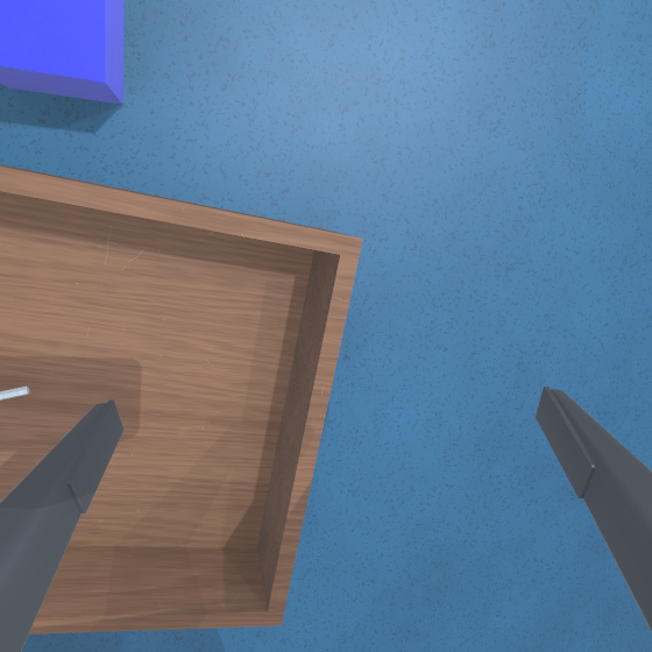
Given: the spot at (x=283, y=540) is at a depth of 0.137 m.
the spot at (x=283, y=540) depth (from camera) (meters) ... 0.137
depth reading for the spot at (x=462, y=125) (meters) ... 0.152
